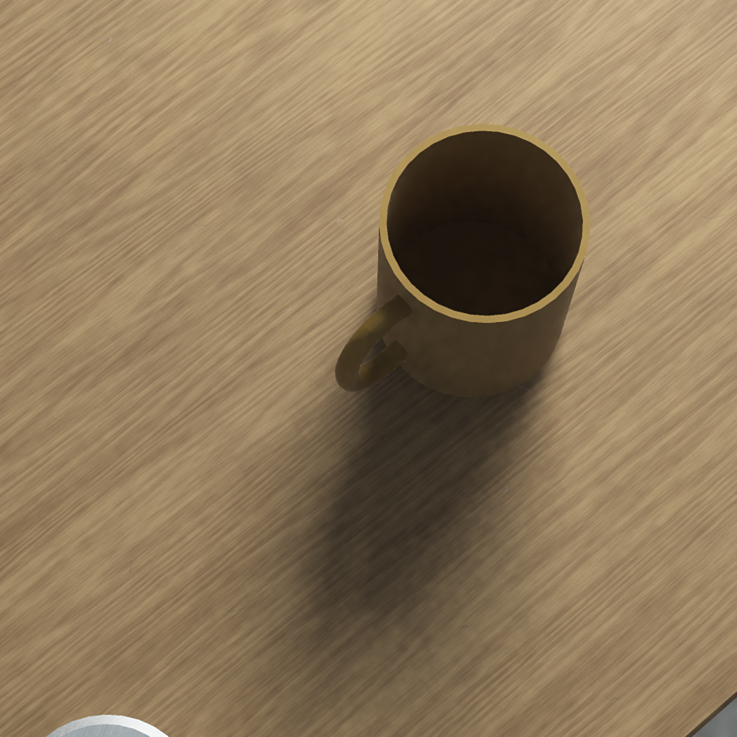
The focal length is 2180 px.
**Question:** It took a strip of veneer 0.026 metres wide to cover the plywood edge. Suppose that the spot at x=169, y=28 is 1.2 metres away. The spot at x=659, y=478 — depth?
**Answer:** 1.131 metres

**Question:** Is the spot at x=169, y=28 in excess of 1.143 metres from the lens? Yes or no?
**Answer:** Yes

